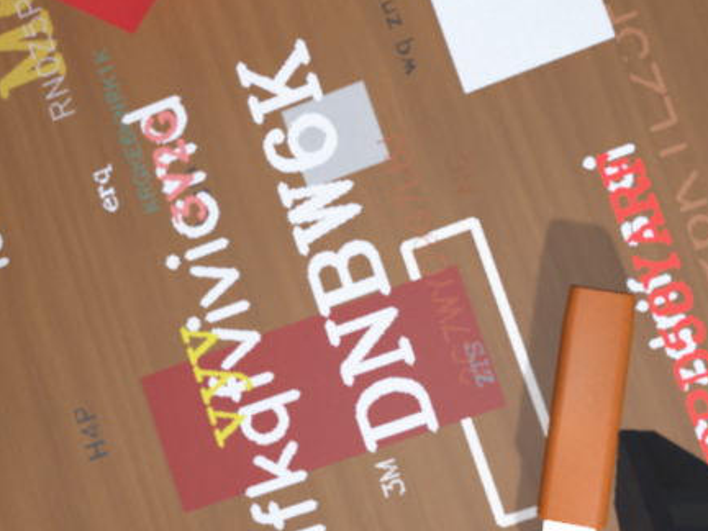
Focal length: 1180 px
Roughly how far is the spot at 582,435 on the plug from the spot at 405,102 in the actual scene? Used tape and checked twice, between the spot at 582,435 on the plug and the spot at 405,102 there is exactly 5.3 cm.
5.3 cm.
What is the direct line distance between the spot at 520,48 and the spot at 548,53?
0.4 cm.
